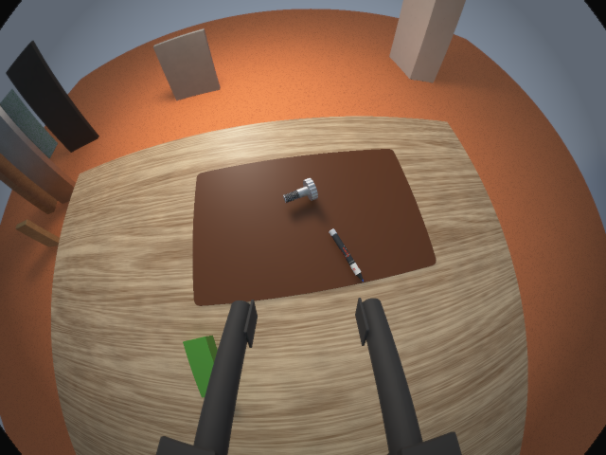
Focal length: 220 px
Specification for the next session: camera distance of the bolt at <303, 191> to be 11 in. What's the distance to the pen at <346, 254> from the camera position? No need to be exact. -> 14 in
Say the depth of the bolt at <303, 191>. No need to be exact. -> 15 in
